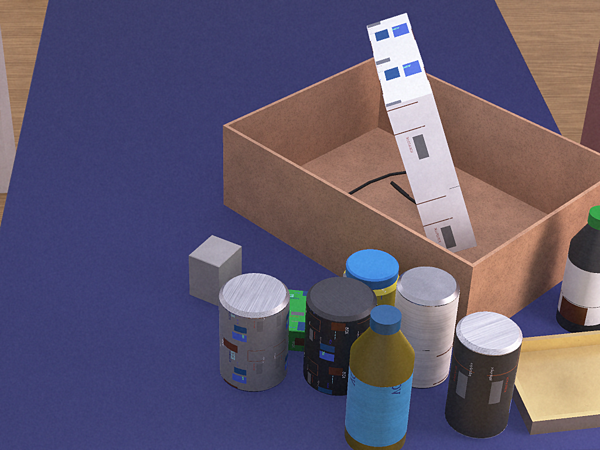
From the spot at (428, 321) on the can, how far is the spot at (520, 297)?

I'd say 20.2 cm.

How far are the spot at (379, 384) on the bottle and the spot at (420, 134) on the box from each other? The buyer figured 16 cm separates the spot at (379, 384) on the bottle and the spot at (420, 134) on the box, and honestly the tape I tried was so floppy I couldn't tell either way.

Roughly 31.1 cm in a straight line.

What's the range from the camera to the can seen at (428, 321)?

Maybe 124.6 cm.

